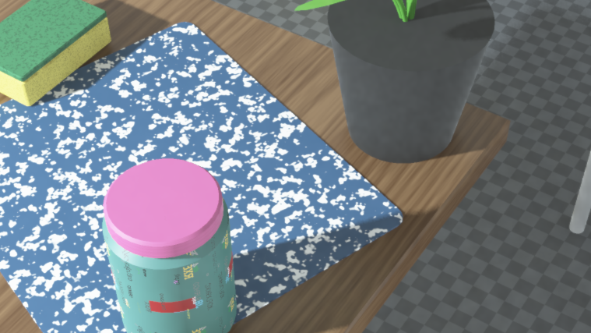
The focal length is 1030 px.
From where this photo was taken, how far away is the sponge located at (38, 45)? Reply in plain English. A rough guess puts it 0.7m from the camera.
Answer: Maybe 0.897m.
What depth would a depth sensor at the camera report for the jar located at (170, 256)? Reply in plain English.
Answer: It's roughly 0.632m from the lens.
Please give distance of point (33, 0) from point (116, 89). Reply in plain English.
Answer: roughly 0.122m
